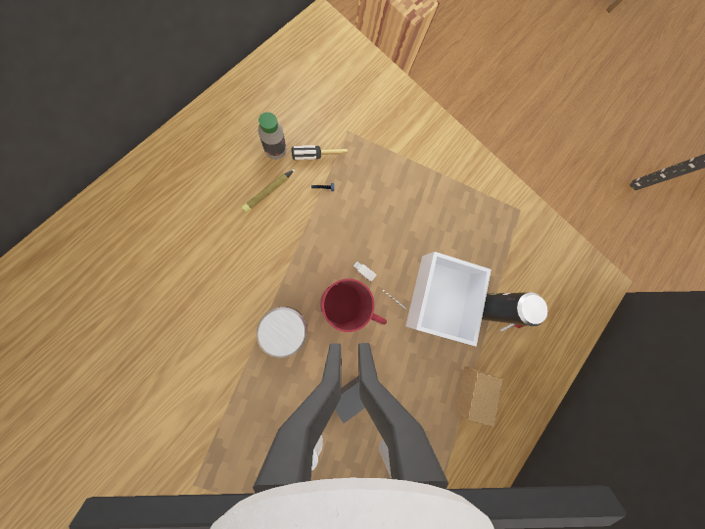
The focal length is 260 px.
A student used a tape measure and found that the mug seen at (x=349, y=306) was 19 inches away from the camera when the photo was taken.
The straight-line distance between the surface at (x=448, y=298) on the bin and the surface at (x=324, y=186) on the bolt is 13 inches.
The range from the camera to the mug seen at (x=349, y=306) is 19 inches.
